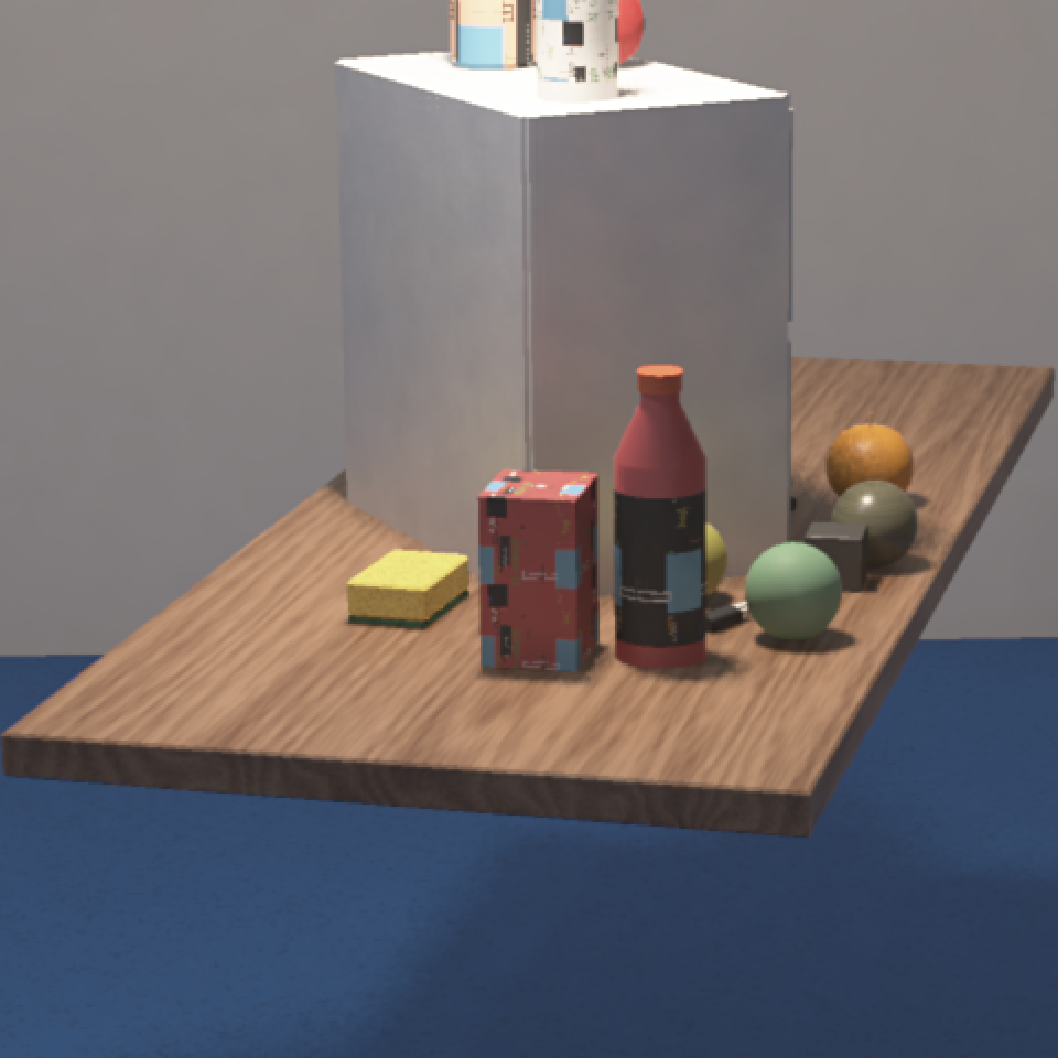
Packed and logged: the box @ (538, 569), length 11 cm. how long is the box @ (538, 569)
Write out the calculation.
True span = 11.0 cm (from the question)
Answer: 11.0 cm
